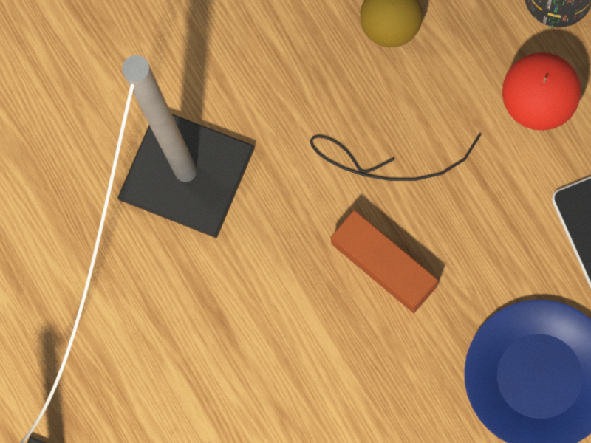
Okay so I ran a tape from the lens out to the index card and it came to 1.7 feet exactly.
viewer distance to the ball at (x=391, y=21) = 6 feet
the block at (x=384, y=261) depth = 6 feet
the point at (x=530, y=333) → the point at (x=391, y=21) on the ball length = 1 foot
